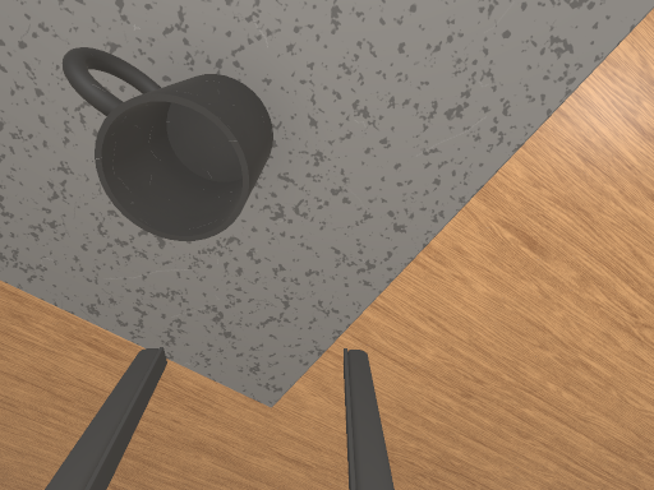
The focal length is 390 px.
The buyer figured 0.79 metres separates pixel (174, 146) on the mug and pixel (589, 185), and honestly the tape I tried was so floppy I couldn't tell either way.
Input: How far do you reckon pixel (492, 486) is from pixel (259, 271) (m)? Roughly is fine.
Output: 1.8 metres
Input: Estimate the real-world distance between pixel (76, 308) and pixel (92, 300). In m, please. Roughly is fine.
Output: 0.02 metres
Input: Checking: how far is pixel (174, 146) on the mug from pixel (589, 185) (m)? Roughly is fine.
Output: 1.07 metres
